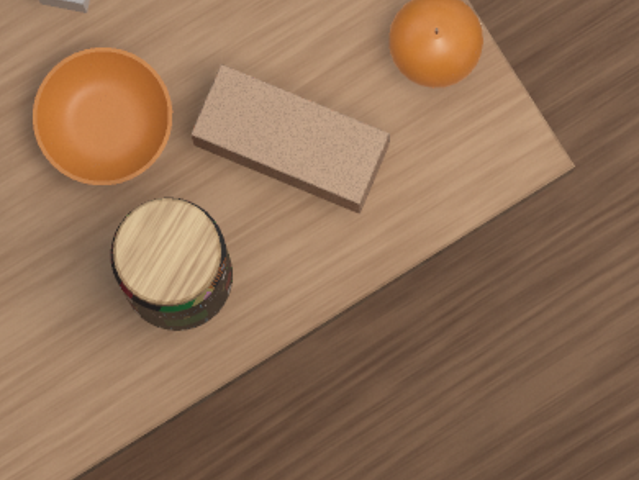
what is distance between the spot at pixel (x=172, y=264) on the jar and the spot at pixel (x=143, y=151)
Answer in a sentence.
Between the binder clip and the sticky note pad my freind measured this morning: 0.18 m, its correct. The straight-line distance between the spot at pixel (x=172, y=264) on the jar and the spot at pixel (x=143, y=151) is 0.17 m.
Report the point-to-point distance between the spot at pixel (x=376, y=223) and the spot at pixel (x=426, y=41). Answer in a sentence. The vector from the spot at pixel (x=376, y=223) to the spot at pixel (x=426, y=41) has a length of 0.14 m.
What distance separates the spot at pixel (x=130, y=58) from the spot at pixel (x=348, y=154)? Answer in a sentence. Measured in 3D, the distance from the spot at pixel (x=130, y=58) to the spot at pixel (x=348, y=154) is 0.18 m.
